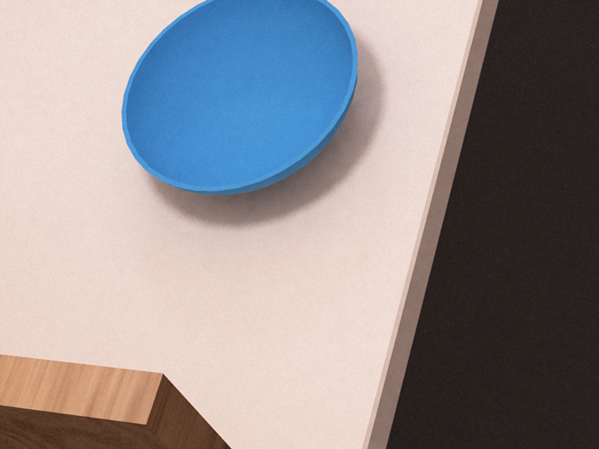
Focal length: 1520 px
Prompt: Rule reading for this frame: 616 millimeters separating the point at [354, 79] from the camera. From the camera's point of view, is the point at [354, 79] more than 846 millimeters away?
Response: Nope

